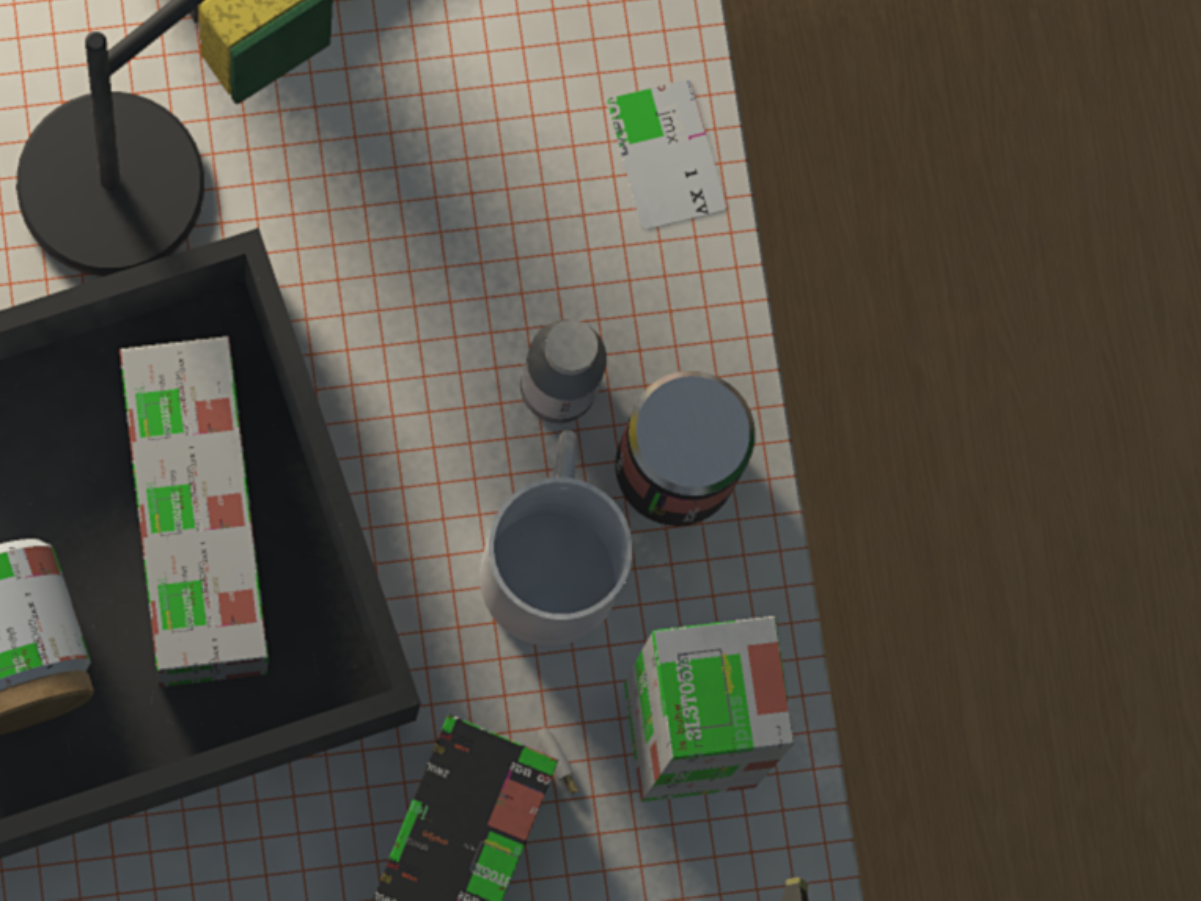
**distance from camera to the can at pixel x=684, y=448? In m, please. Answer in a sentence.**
The camera is separated from the can at pixel x=684, y=448 by 2.69m.

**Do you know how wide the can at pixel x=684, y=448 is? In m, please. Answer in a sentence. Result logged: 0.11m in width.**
The width of the can at pixel x=684, y=448 is 0.11m.

